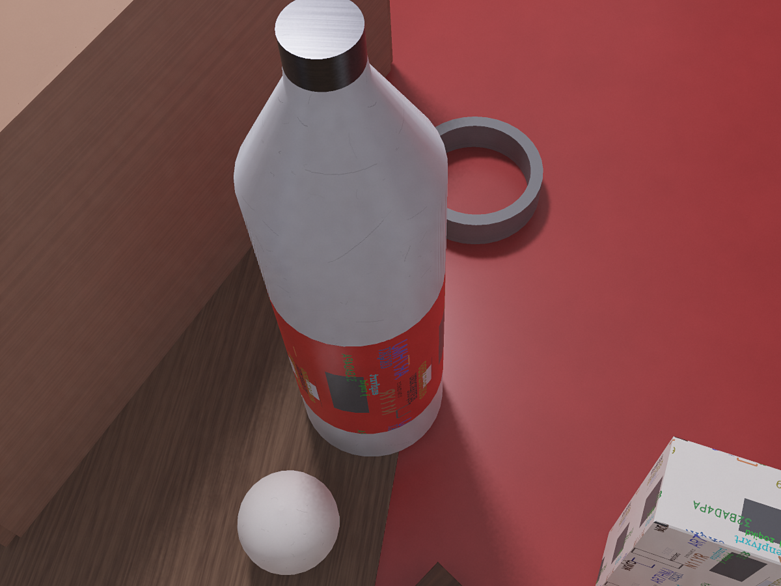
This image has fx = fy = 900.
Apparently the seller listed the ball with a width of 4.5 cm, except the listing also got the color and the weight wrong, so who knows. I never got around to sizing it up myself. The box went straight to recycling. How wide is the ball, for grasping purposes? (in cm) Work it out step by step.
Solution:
Distance ≈ 49.3 cm
Edge pixels: (237, 522), (338, 522)
Span in pixels = 338 - 237 = 101 px
Physical span = distance × span in pixels / focal length = 49.3 × 101 / 900 = 5.5 cm
